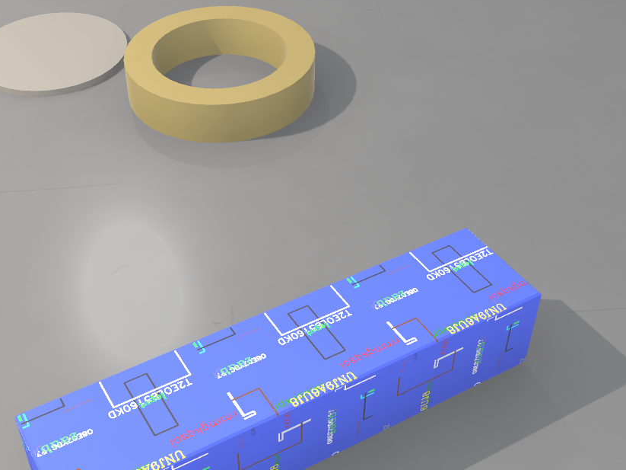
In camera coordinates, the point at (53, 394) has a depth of 371 millimetres.
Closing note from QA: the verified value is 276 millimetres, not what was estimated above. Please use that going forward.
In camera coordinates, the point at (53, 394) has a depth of 276 millimetres.
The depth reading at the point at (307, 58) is 388 millimetres.
